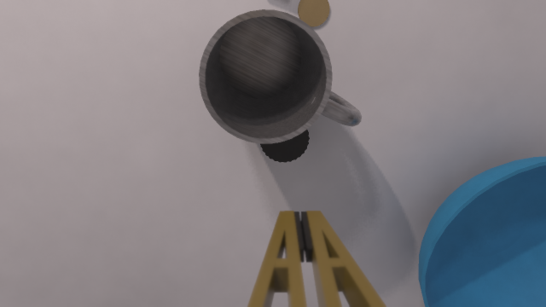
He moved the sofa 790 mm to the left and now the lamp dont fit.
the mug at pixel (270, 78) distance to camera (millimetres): 268
